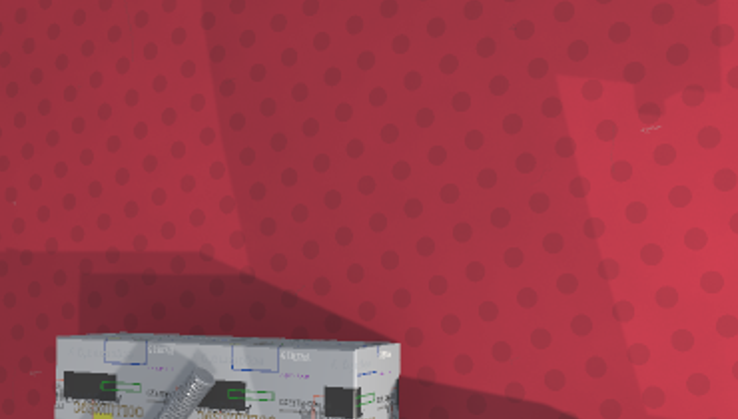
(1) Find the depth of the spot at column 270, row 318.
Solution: The depth is 14.6 inches.
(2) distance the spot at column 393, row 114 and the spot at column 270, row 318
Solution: roughly 3.9 inches
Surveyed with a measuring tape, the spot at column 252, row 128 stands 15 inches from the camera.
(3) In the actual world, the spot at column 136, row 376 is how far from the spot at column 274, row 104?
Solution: It comes to 4.9 inches.
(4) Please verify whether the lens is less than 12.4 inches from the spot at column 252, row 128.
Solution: No.
